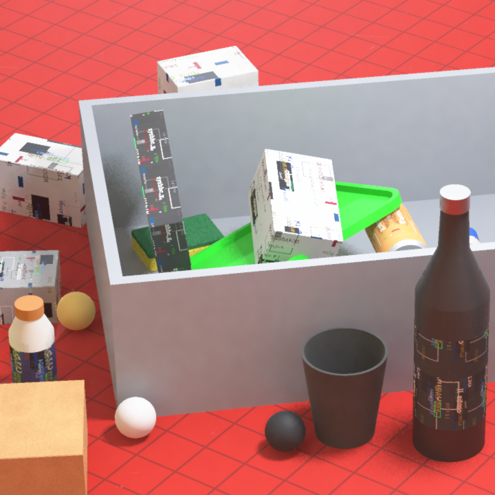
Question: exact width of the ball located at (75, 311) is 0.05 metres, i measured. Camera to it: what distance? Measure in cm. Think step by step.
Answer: Actual span ≈ 5.0 cm, as given
Edge pixels: (56, 310), (95, 310)
Span in the image = 95 - 56 = 39 px
Focal length ≈ 2450 px
Depth = focal length * actual span / span in the image = 2450 * 5.0 / 39 = 314.1 cm
